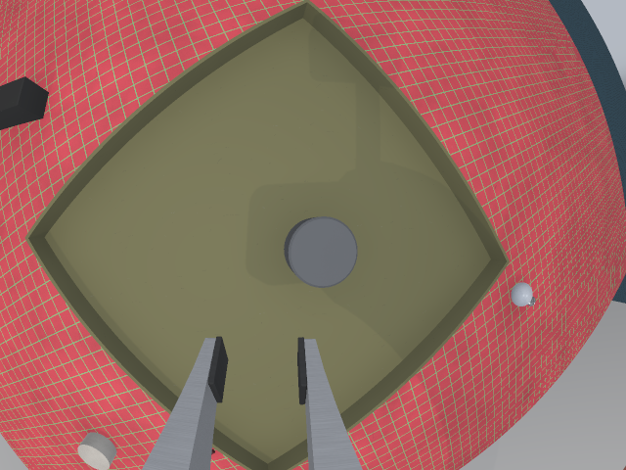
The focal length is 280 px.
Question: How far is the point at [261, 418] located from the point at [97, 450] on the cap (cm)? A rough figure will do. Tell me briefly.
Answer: About 17 centimeters apart.

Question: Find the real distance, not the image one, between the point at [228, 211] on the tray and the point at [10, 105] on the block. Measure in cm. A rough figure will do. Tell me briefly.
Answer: Just about 22 centimeters.

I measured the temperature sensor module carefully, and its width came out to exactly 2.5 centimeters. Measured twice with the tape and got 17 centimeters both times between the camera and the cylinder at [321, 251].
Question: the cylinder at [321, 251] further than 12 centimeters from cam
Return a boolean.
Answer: true

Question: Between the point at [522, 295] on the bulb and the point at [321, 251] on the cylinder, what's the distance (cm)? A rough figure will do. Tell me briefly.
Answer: It comes to 22 centimeters.

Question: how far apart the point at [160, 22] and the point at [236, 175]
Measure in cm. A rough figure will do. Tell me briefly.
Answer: 16 centimeters

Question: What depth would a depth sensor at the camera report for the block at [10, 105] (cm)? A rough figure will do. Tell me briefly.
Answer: That's 11 centimeters.

